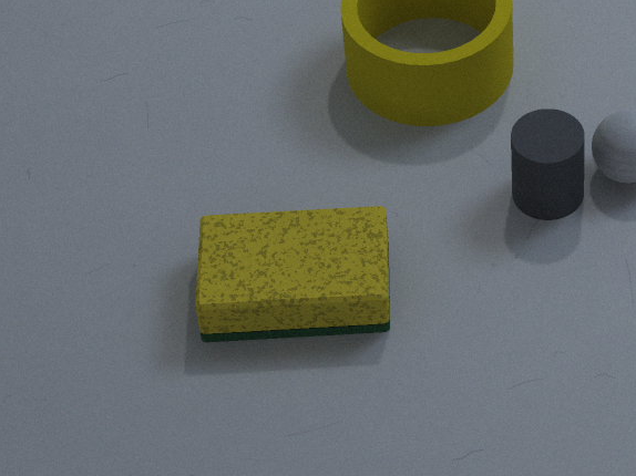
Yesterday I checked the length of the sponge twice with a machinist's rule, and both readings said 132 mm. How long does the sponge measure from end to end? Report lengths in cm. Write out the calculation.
Physical size = 13.2 cm (your figure)
There's nothing to calculate: the length is 13.2 cm.
